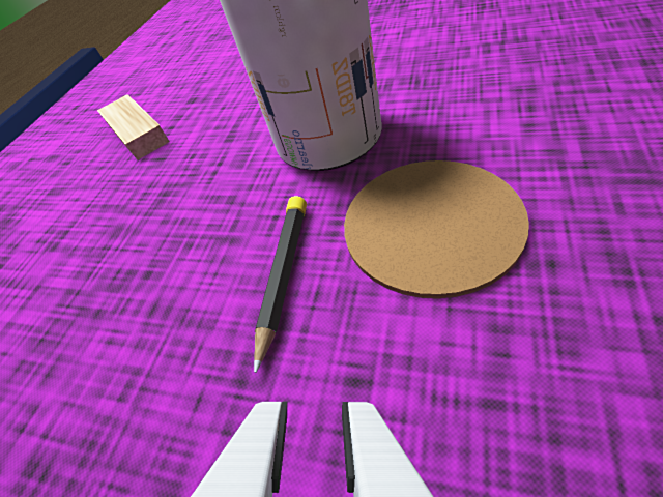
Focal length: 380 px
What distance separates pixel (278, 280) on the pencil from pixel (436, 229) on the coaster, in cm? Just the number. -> 8.4
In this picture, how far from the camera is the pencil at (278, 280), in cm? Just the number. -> 18.7
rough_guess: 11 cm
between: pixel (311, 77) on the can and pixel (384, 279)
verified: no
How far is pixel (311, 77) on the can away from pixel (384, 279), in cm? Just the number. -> 10.9
